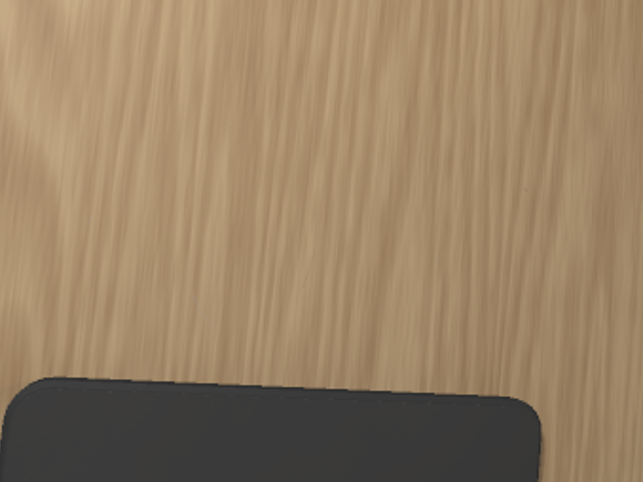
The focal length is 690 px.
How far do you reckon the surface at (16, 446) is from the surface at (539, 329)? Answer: 151 millimeters
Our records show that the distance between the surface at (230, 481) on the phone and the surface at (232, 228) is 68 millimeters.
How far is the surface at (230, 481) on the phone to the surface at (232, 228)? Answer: 68 millimeters
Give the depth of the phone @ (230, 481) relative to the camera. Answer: 186 millimeters
